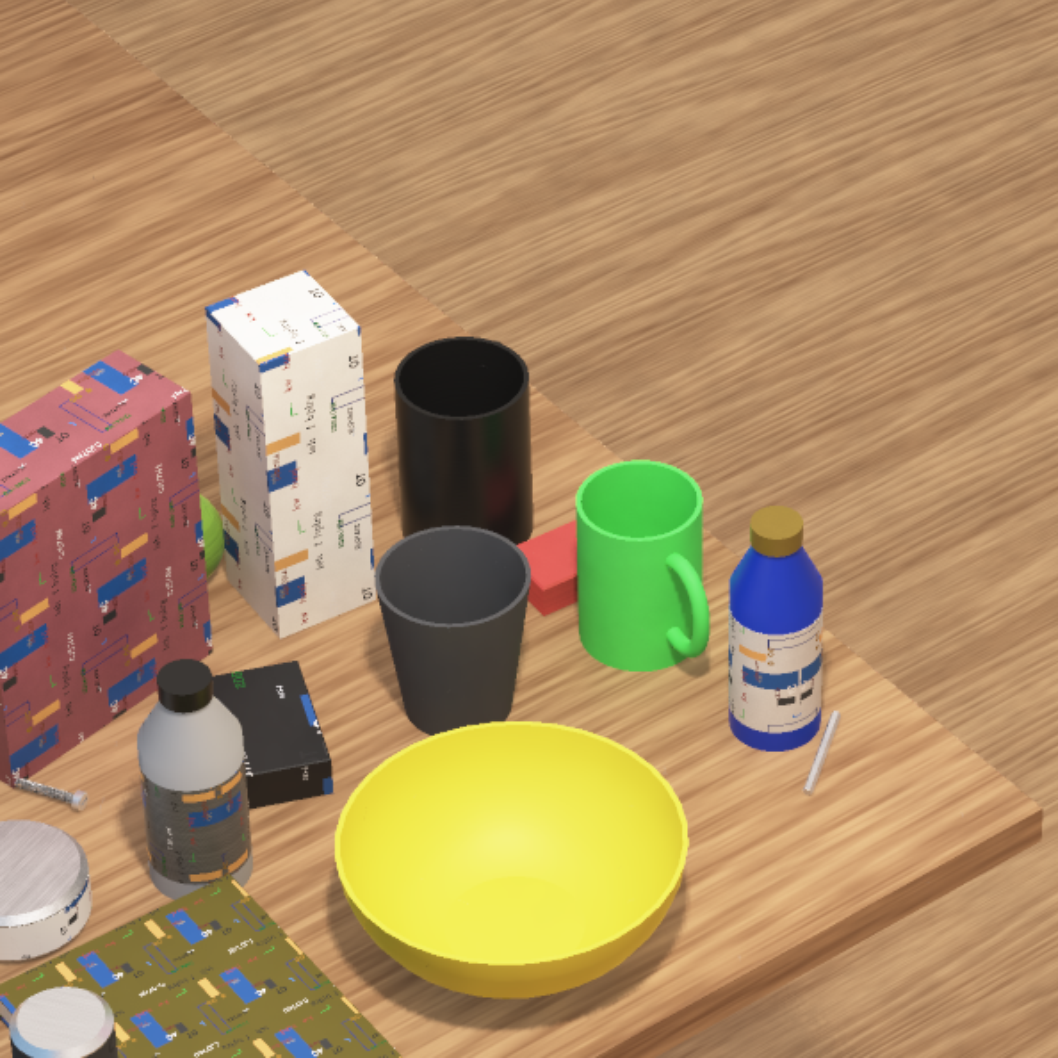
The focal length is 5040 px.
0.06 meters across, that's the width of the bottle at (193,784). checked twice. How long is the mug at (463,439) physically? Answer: About 0.12 meters
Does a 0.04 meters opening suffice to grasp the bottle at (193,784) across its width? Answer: No
